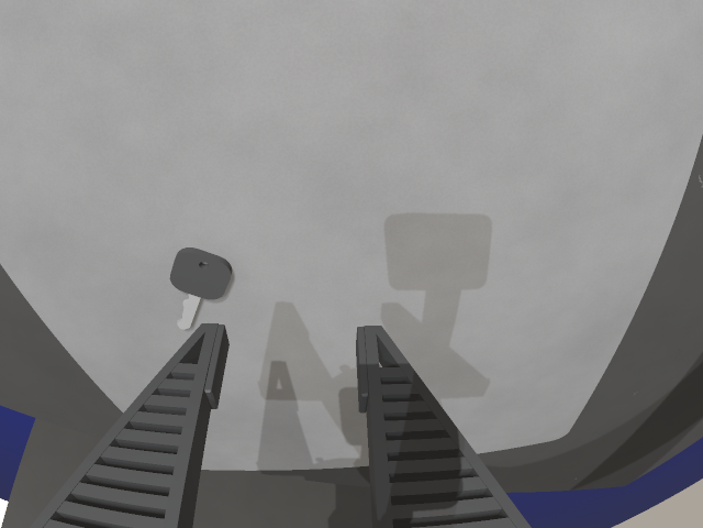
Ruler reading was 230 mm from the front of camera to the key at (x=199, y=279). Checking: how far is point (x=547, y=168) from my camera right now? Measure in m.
roughly 0.194 m
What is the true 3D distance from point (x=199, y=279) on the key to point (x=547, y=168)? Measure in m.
roughly 0.184 m
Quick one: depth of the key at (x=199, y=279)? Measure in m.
0.23 m
